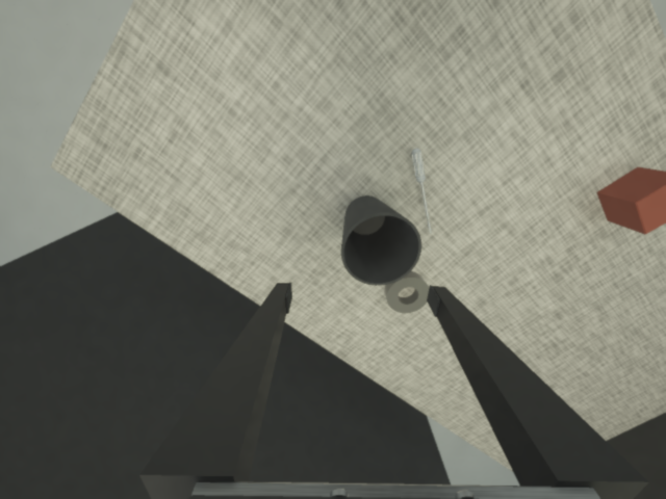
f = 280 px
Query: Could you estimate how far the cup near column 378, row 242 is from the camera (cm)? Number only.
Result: 36.9
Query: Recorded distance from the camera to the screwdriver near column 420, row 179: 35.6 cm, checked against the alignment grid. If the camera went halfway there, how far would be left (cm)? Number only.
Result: 17.8
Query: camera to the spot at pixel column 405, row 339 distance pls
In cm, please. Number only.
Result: 49
